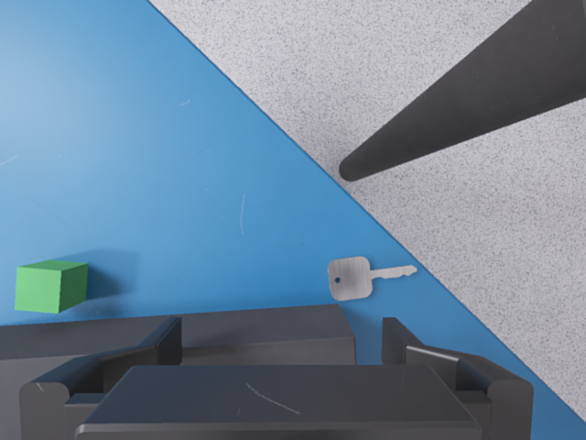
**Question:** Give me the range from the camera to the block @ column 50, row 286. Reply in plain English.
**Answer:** The depth is 18.8 centimeters.

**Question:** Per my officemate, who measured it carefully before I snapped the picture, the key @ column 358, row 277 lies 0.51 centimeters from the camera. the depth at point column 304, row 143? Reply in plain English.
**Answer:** I'd say 112.4 centimeters.

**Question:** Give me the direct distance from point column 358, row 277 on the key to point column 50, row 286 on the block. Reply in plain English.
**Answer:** About 18.7 centimeters apart.

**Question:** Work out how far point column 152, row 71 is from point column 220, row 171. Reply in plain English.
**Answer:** The distance is about 7.8 centimeters.

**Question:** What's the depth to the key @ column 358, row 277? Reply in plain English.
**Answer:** I think there's been a mix-up: it looks like 21.2 centimeters, not 0.51 centimeters.

